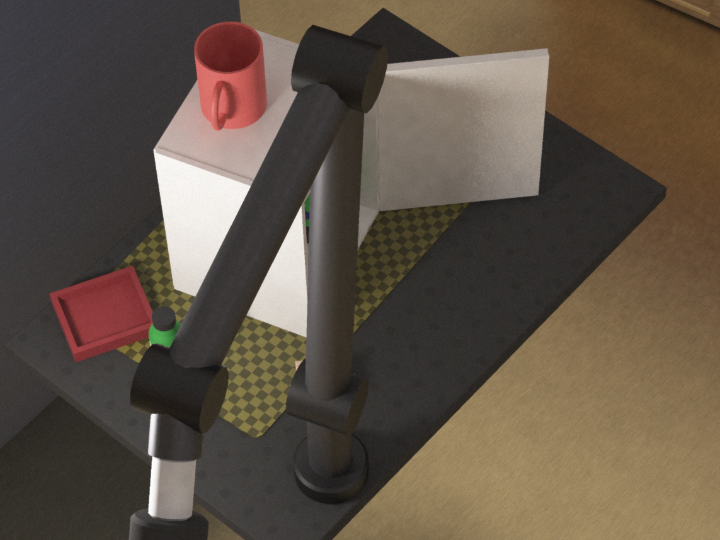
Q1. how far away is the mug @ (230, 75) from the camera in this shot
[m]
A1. 2.74 m.

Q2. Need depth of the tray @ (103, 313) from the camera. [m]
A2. 3.02 m.

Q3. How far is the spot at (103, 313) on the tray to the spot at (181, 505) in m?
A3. 0.73 m.

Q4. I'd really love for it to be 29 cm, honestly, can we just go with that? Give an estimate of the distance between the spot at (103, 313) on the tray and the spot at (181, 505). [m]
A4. 0.73 m.

